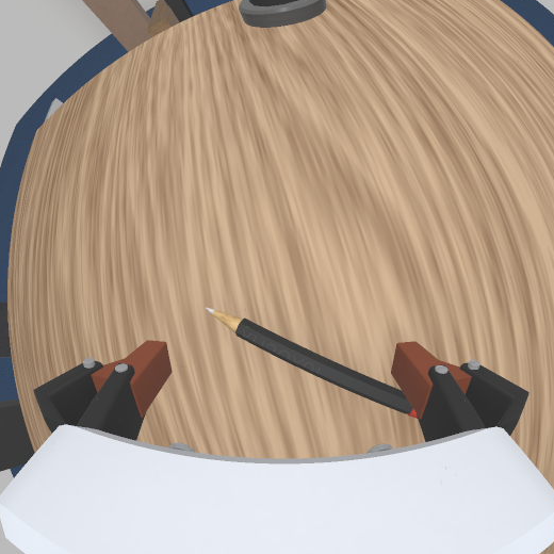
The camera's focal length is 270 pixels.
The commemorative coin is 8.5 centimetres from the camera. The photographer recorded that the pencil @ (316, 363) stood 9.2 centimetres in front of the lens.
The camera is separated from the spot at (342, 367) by 9.2 centimetres.
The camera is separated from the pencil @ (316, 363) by 9.2 centimetres.
